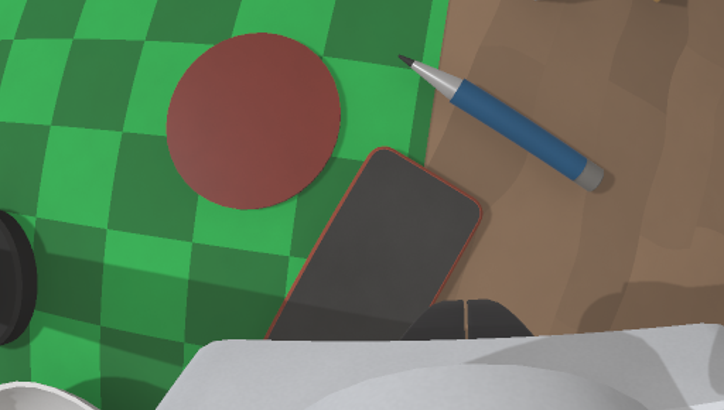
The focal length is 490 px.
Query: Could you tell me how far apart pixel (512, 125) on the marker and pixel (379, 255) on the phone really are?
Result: 10.3 centimeters
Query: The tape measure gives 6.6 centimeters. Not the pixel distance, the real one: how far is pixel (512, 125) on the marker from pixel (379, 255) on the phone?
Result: 6.6 centimeters
